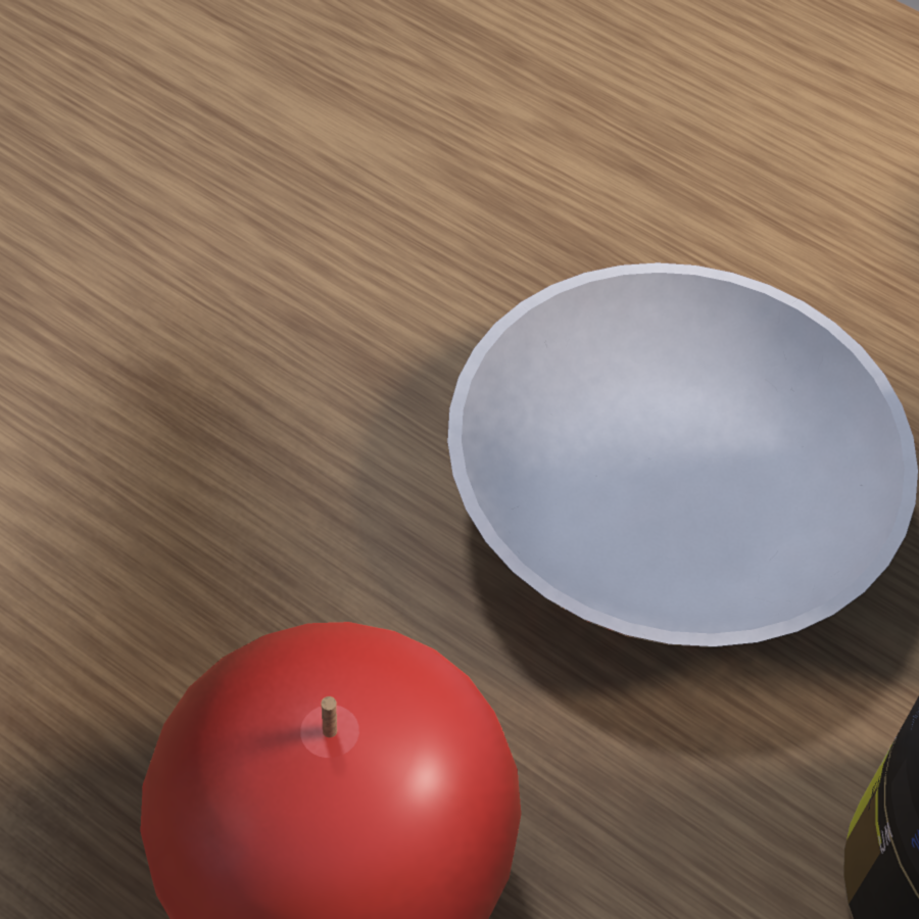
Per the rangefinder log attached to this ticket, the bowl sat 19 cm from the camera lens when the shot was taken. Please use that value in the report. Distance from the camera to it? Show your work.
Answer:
Depth = 19.0 cm (given)
There's nothing to calculate: the depth is 19.0 cm.
